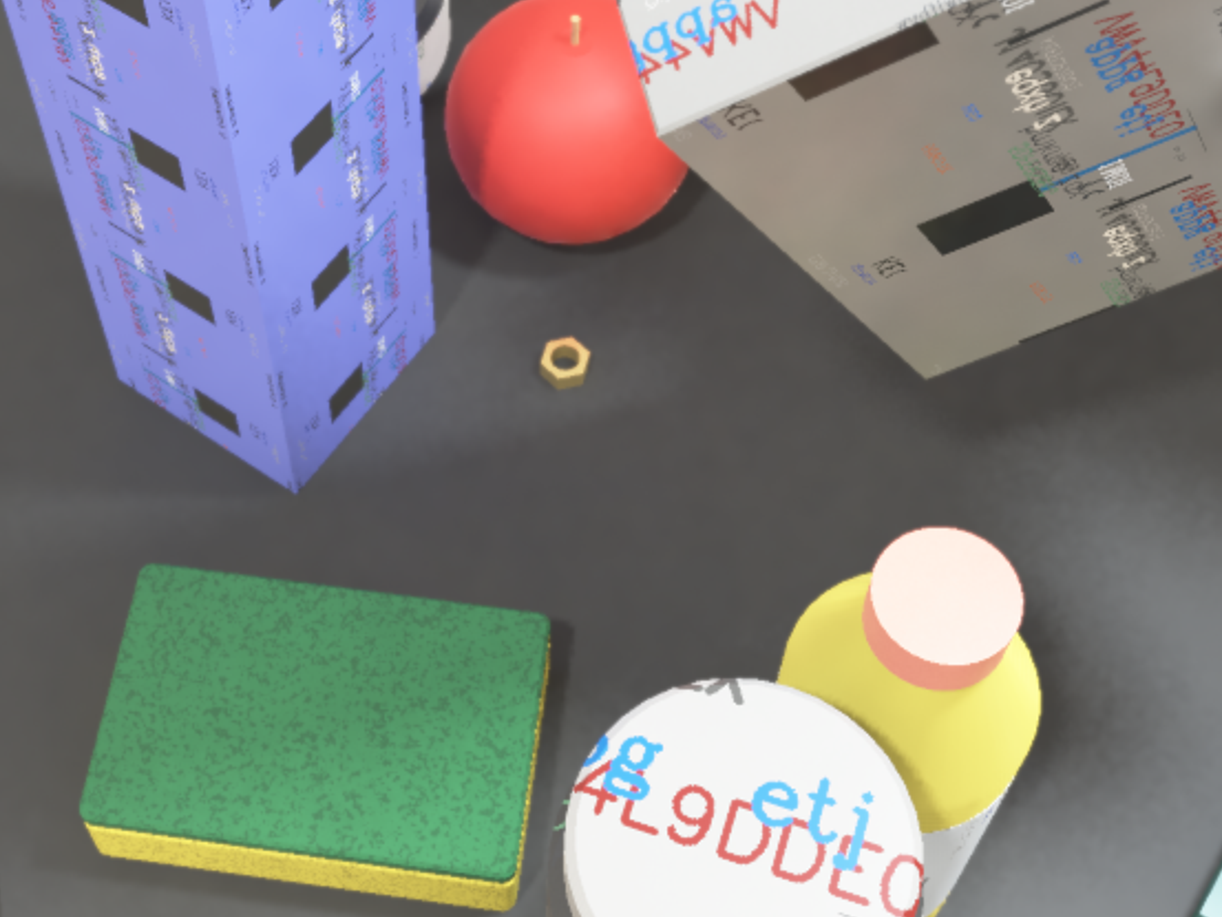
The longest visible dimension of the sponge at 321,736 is 0.11 metres.
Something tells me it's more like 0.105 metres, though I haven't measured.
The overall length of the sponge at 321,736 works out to 0.11 metres.
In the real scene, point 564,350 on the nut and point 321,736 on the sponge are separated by 0.148 metres, point to point.
